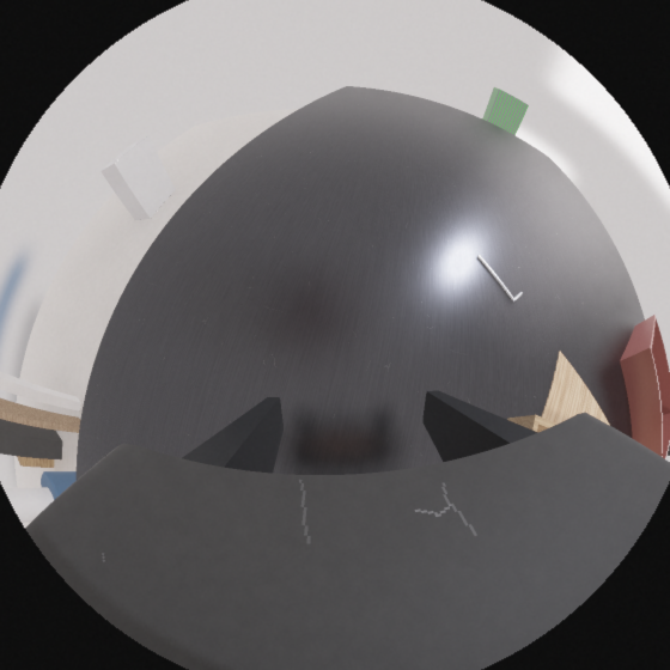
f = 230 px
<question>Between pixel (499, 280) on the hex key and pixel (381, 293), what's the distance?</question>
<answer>0.133 m</answer>
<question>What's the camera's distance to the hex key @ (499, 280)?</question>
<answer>0.186 m</answer>
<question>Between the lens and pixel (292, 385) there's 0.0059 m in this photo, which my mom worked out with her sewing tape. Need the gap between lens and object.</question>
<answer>It looks closer to 0.153 m, so I'd double-check that 0.0059 m.</answer>
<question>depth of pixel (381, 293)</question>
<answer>0.179 m</answer>
